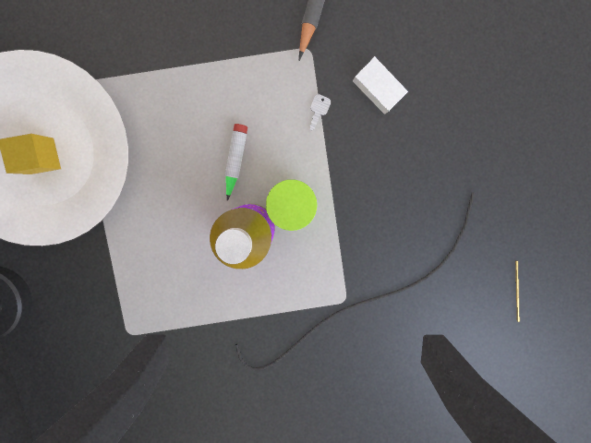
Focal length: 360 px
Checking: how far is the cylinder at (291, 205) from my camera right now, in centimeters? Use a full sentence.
The distance between the lens and the cylinder at (291, 205) is 38.2 centimetres.
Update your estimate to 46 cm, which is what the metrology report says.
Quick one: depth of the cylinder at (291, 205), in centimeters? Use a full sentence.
The depth of the cylinder at (291, 205) is 46 centimetres.
